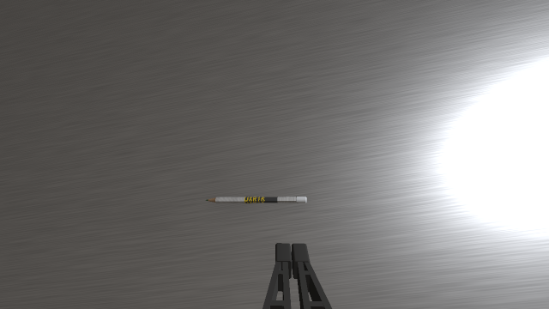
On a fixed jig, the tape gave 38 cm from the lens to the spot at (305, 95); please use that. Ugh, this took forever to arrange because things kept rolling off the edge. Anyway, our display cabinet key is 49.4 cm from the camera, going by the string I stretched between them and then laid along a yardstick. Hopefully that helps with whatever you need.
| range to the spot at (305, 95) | 38 cm. |
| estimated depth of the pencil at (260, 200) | 32.1 cm. |
